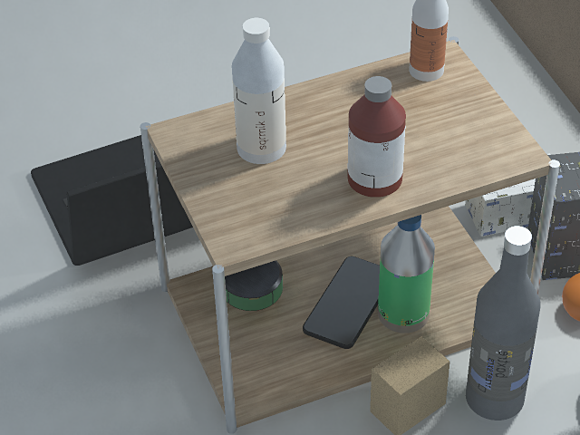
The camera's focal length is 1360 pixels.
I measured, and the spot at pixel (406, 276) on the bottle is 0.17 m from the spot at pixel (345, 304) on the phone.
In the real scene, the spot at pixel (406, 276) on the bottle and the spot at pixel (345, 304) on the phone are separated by 0.17 m, point to point.
